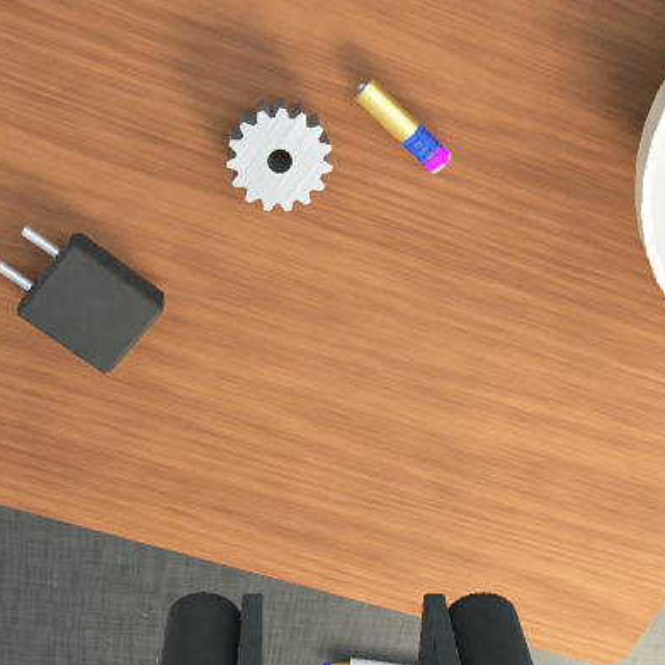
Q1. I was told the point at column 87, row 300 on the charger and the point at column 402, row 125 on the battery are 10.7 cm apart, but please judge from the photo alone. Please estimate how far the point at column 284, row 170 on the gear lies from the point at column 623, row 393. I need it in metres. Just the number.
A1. 0.191

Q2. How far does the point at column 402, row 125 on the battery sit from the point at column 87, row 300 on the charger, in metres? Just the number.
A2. 0.141

